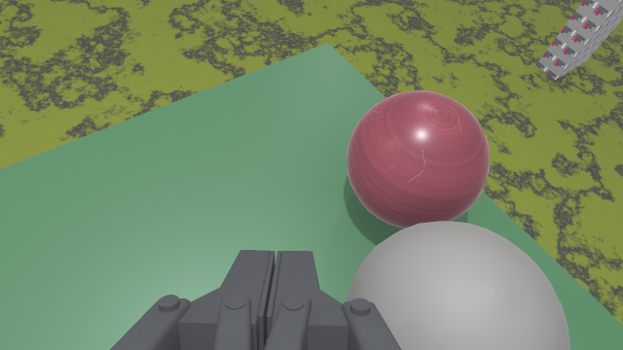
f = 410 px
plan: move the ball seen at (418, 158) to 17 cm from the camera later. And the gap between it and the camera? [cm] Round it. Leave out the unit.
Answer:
15
